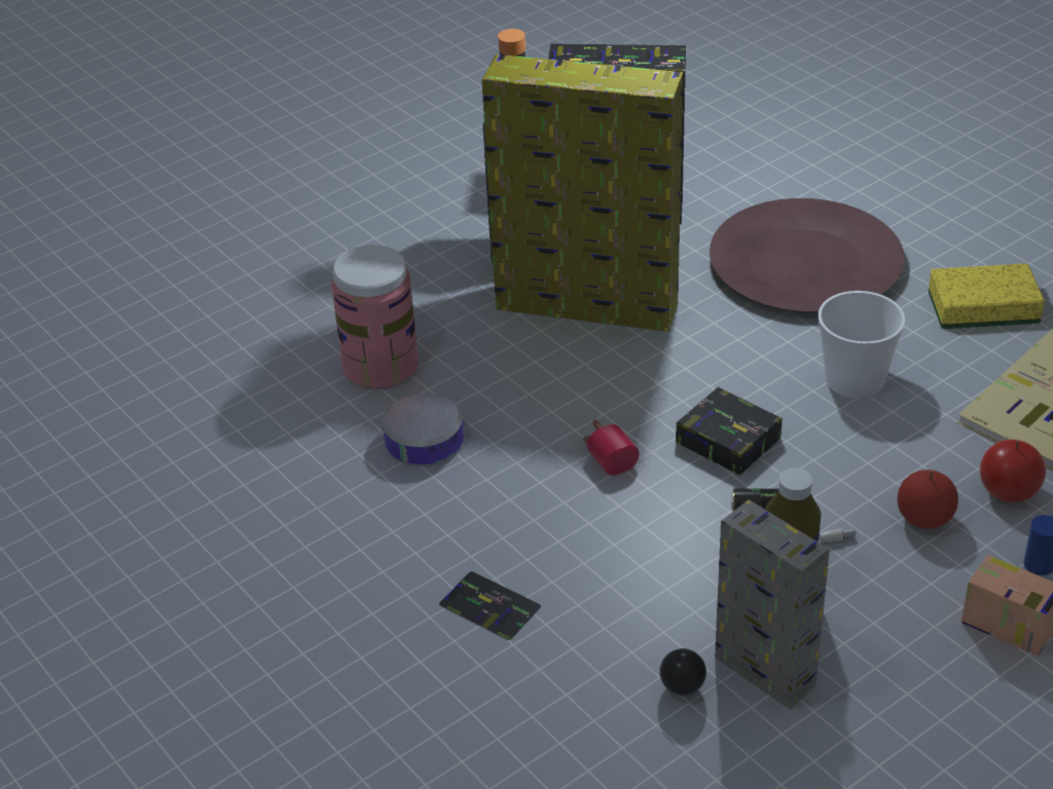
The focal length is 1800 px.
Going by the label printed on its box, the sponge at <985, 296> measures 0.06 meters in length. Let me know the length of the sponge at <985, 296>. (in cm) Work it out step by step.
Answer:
True size = 6.0 cm (from the question)
There's nothing to calculate: the length is 6.0 cm.
